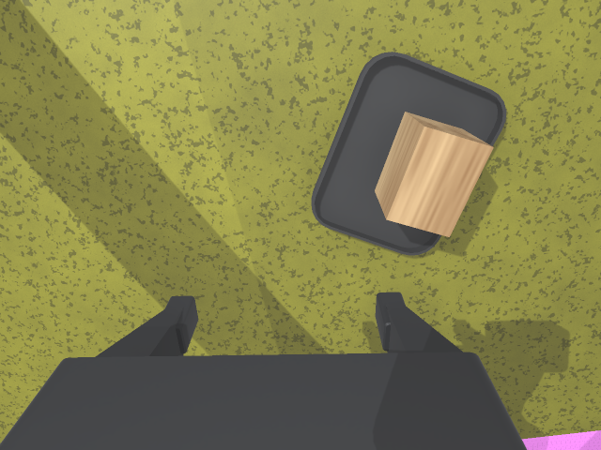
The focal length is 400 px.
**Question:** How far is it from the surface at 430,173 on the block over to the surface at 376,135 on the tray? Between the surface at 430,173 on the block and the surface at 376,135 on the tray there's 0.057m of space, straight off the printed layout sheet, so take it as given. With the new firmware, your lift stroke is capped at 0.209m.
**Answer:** 0.057m

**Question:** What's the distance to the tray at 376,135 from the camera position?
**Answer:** 0.267m

